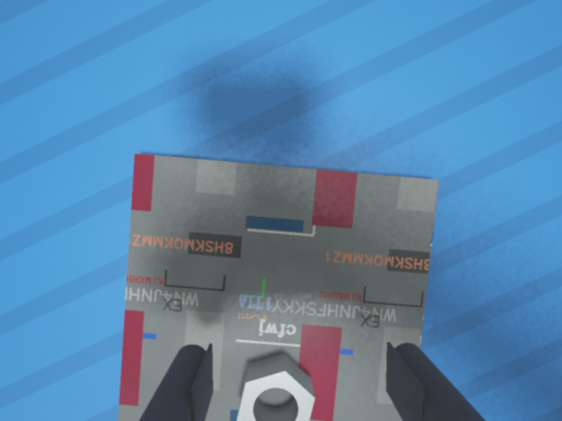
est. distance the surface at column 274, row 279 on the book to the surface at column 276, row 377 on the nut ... 4.4 cm
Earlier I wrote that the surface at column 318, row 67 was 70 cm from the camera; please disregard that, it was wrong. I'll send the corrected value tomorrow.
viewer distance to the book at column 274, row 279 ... 16.7 cm
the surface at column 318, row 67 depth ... 17.1 cm
